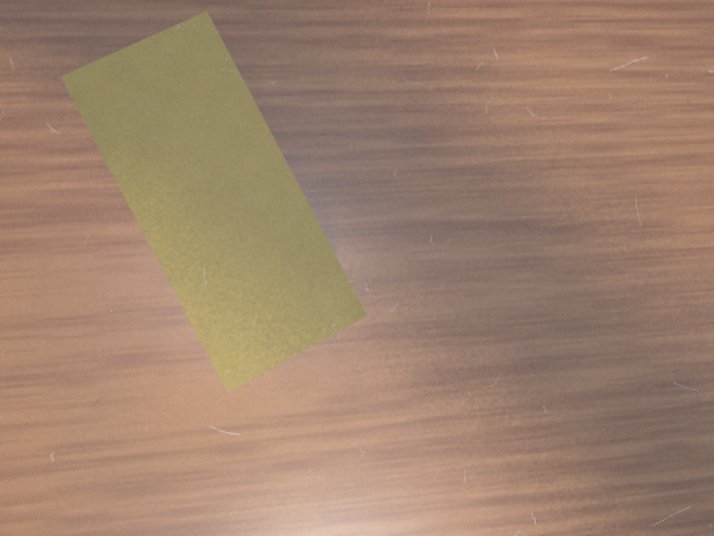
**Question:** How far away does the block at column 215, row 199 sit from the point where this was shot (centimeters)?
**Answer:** 18.9 cm

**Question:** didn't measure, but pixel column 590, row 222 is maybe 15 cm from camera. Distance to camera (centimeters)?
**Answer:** 27.4 cm

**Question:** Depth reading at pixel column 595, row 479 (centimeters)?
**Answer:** 26.9 cm

